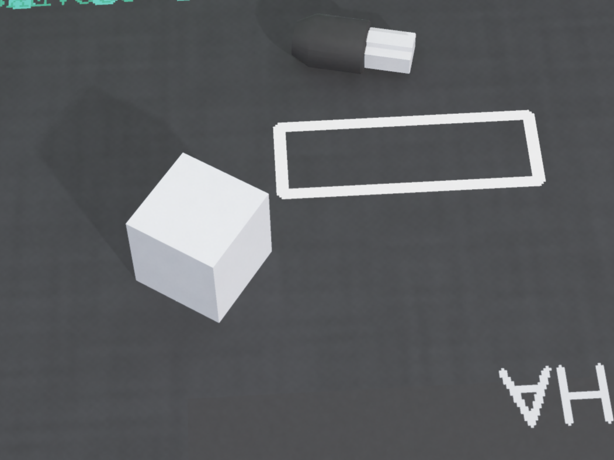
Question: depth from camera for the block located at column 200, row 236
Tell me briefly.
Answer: Roughly 18.1in from the viewpoint.

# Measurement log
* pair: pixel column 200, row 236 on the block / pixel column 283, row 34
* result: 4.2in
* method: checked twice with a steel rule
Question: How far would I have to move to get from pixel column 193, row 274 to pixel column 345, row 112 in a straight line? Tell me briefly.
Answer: 3.5in

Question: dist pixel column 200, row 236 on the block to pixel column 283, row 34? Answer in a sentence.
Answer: I get 4.2in.

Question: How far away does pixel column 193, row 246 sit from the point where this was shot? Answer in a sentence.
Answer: The depth is 17.9in.

